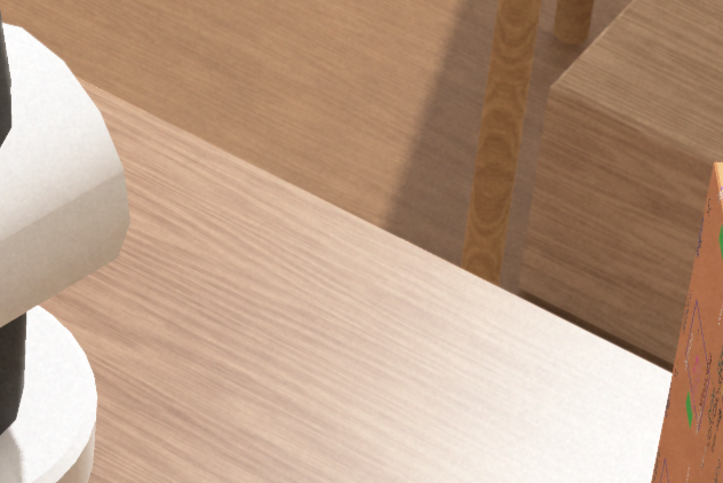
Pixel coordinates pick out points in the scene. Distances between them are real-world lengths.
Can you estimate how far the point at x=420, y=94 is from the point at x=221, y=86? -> approx. 0.15 m
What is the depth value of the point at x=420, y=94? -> approx. 3.11 m
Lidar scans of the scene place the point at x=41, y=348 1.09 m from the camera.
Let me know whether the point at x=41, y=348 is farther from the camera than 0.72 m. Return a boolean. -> true
